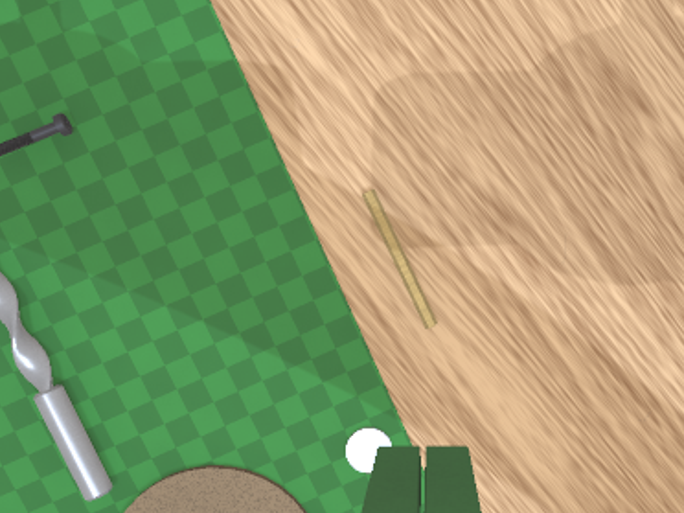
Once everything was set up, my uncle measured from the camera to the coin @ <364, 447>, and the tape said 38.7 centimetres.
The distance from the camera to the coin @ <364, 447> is 38.7 centimetres.
